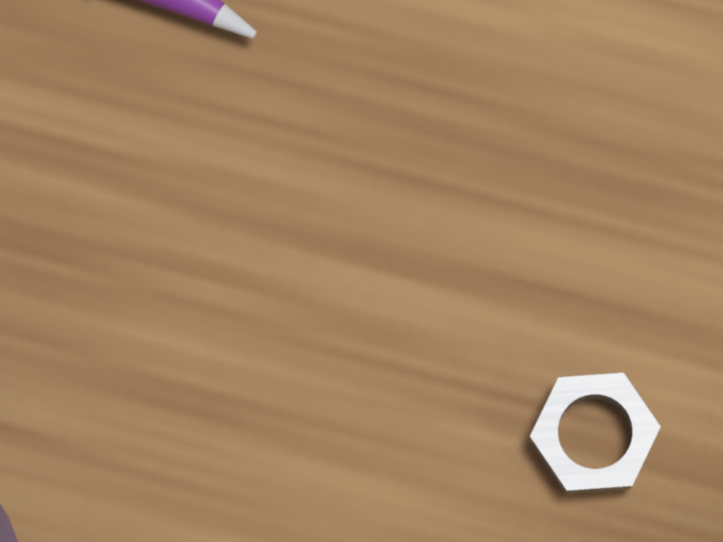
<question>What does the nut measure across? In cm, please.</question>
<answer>1.9cm.</answer>
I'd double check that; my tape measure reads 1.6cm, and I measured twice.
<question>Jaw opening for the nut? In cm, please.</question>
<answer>1.6cm.</answer>
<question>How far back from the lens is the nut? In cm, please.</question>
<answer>49.2cm.</answer>
